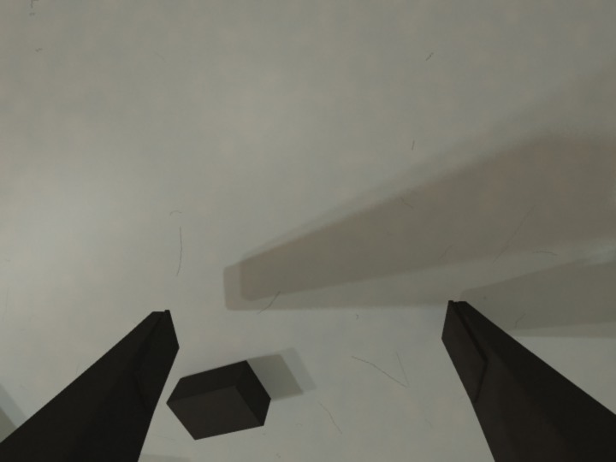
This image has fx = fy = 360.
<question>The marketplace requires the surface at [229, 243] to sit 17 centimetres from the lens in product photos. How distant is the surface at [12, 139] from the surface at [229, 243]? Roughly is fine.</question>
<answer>8 centimetres</answer>
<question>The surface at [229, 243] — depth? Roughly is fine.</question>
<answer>12 centimetres</answer>
